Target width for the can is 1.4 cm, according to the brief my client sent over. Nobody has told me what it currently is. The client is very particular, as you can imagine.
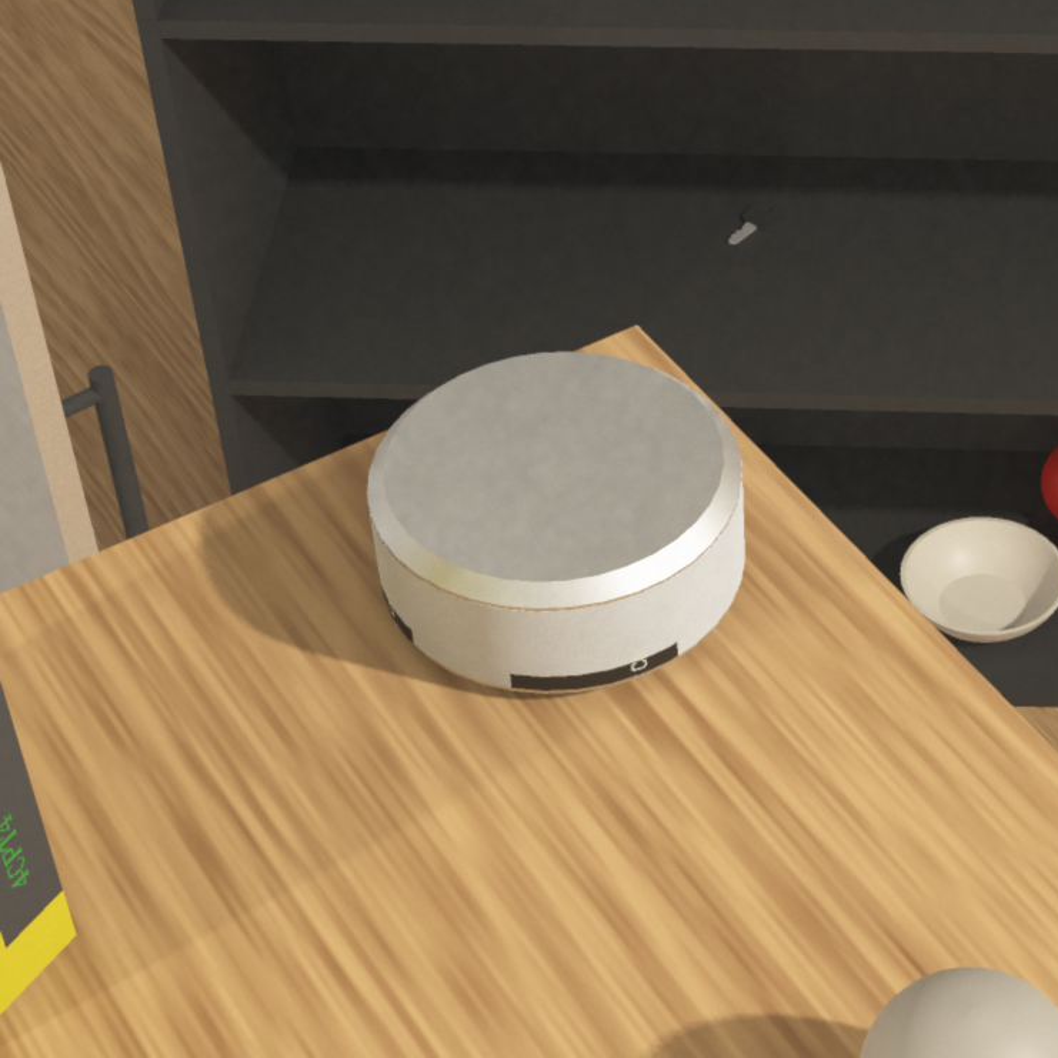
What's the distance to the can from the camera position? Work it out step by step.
Actual size ~ 8.2 cm
Opposite edges: (373, 532), (742, 513)
Apparent size = sqrt((742 - 373)**2 + (532 - 513)**2) = 369 px
Focal length ~ 2780 px
Distance = focal length * actual size / apparent size = 2780 * 8.2 / 369 = 61.8 cm
